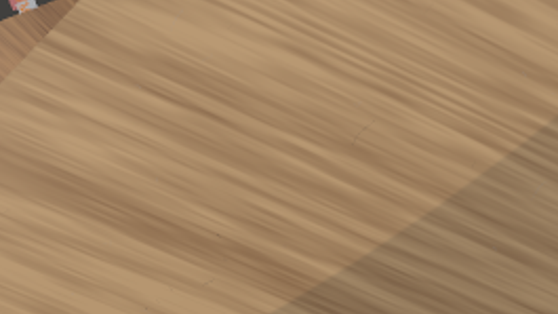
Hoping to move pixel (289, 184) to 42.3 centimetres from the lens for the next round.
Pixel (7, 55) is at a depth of 38.2 centimetres.
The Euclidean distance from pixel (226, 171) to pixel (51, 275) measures 9.8 centimetres.
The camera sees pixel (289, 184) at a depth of 41.8 centimetres.
